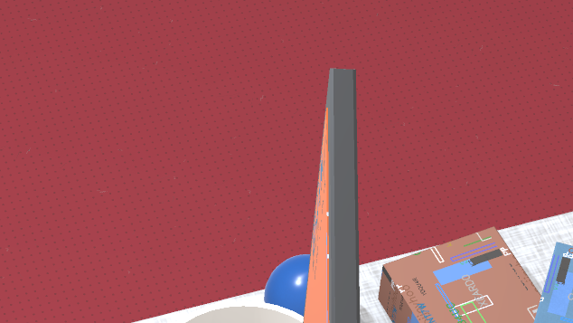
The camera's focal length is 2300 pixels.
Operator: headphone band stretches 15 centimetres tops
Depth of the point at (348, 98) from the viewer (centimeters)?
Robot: 69 centimetres
